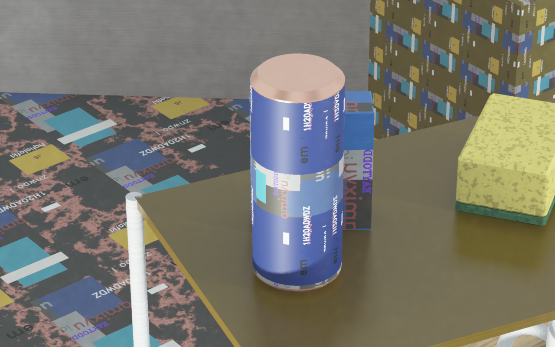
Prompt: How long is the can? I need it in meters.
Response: 0.14 meters

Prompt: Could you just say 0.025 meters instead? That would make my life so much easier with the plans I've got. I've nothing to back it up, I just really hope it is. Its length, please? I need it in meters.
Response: 0.14 meters

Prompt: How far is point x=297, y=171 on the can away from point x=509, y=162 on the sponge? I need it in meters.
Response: 0.163 meters

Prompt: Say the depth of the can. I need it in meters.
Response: 1.003 meters

